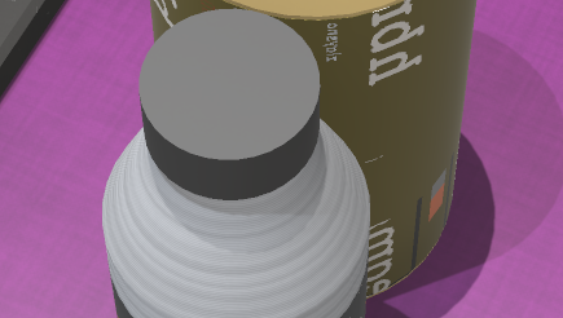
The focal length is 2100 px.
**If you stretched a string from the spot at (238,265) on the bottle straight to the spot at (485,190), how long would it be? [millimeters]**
About 144 mm

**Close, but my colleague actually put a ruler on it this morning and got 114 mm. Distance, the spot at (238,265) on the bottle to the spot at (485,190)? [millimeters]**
114 mm

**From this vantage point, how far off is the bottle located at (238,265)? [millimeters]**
About 286 mm

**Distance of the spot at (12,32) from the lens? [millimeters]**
About 397 mm

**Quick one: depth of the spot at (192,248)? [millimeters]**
About 286 mm

